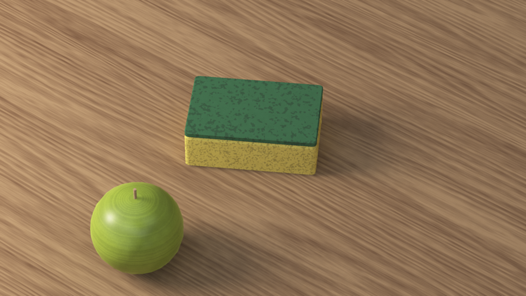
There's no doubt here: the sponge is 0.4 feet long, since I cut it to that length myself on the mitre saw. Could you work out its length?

0.4 feet

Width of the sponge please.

about 0.3 feet

